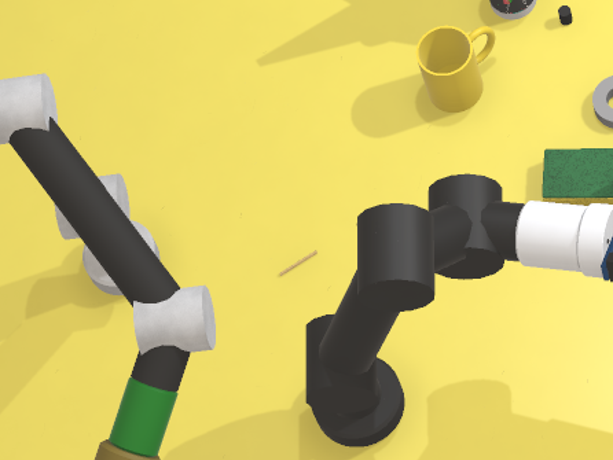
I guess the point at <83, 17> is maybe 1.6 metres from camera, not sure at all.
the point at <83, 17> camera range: 3.83 metres
